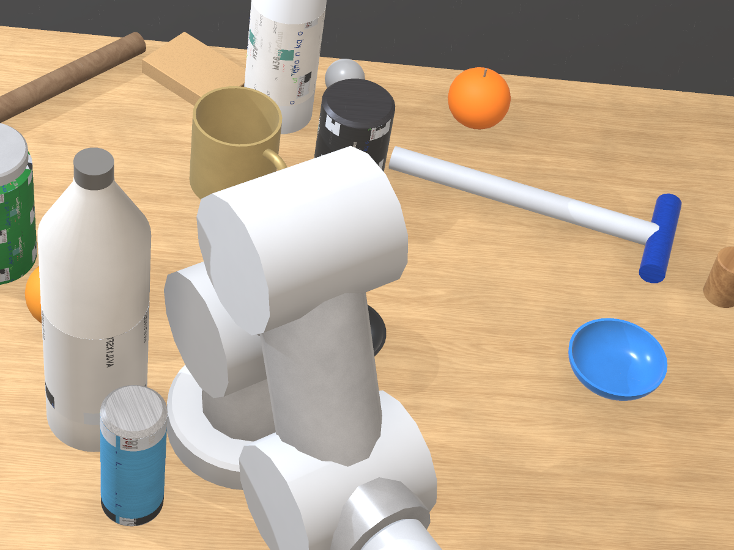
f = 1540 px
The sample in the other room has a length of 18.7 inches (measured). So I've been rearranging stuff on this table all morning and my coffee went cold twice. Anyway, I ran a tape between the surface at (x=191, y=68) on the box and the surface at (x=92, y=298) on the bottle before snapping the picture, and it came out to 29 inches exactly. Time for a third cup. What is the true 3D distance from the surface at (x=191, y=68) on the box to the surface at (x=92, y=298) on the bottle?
29 inches.

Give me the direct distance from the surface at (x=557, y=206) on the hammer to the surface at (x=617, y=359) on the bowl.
10.4 inches.

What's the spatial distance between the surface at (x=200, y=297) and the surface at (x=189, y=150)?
24 inches.

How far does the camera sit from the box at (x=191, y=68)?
90.8 inches.

